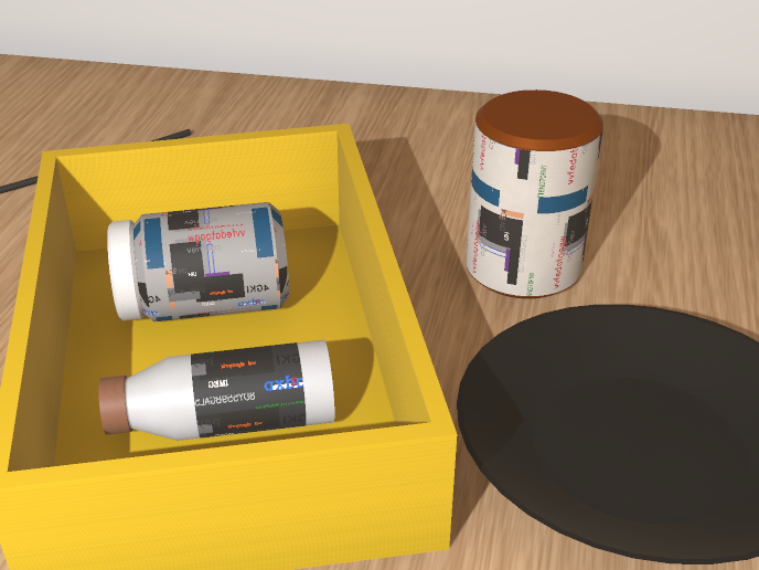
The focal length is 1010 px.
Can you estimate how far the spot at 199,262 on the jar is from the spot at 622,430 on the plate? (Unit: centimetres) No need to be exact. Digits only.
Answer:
25
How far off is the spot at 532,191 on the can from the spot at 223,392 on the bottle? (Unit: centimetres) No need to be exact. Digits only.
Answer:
22
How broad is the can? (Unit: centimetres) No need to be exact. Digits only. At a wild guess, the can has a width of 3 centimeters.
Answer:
7
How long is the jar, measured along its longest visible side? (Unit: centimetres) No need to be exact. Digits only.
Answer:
10
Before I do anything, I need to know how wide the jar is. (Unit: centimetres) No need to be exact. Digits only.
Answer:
6
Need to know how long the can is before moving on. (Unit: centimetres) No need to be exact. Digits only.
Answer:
13
